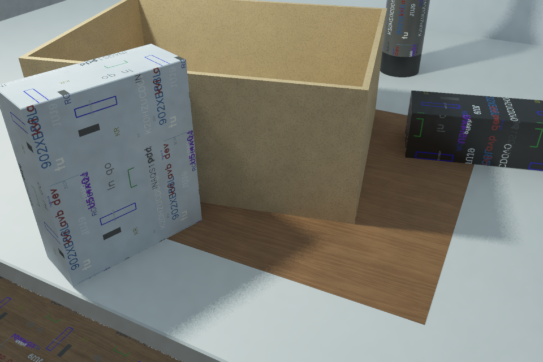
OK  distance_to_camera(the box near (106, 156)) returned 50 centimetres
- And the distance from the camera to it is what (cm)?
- 50 centimetres
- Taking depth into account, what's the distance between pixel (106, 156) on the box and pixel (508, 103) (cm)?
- around 54.3 centimetres
